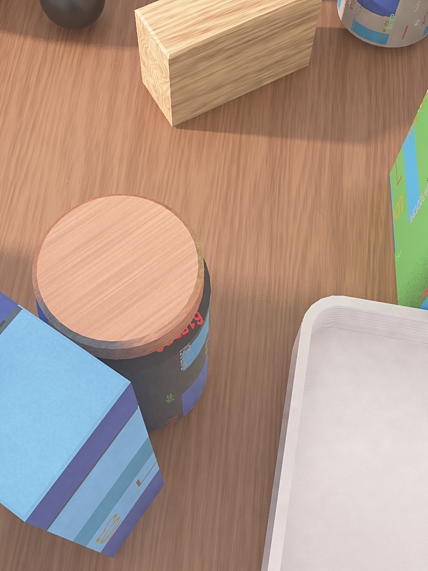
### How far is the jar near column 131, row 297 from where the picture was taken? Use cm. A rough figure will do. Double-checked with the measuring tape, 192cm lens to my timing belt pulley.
23

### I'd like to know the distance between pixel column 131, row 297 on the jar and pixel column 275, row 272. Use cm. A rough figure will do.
15

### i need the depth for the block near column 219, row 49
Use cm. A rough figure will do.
37

